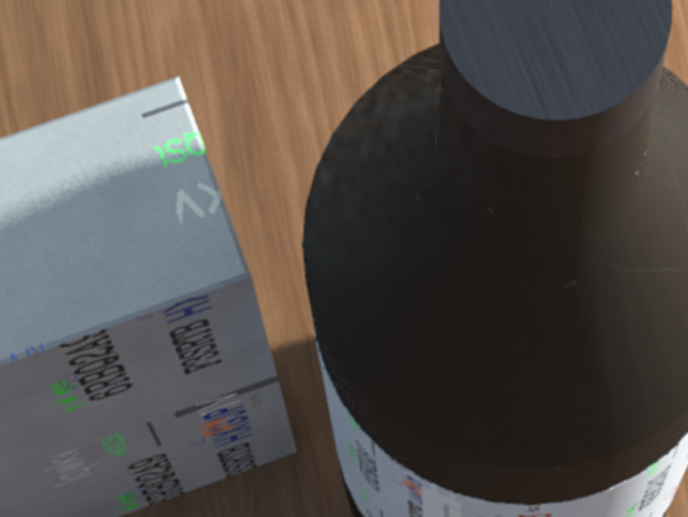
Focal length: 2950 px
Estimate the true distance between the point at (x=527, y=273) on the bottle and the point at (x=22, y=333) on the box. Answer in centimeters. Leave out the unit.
11.1
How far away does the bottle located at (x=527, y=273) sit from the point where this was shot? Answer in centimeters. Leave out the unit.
43.8
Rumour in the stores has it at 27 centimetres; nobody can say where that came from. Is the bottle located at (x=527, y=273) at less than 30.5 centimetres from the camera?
nope
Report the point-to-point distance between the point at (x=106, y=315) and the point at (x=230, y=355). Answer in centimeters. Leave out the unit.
5.4
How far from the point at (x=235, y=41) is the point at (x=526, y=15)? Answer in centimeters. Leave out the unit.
32.3
